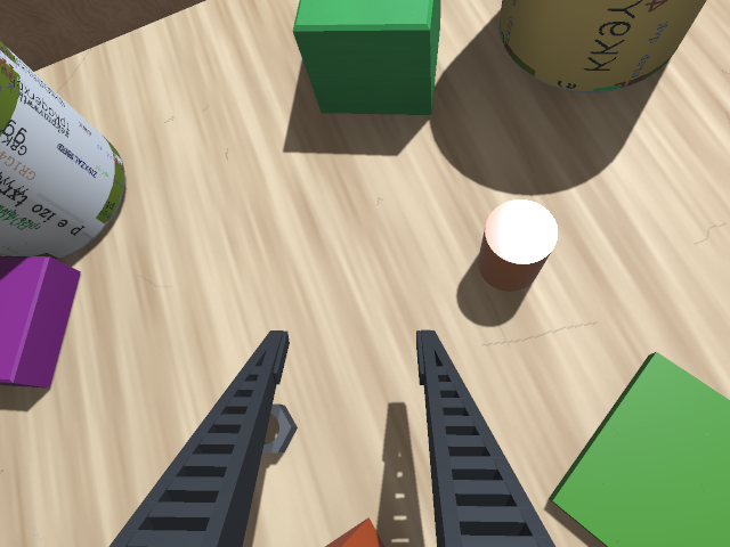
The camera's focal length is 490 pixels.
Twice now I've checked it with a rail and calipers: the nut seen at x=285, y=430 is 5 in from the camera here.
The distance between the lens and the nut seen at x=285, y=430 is 5 in.
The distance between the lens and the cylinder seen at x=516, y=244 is 5 in.
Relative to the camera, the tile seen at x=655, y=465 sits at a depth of 4 in.
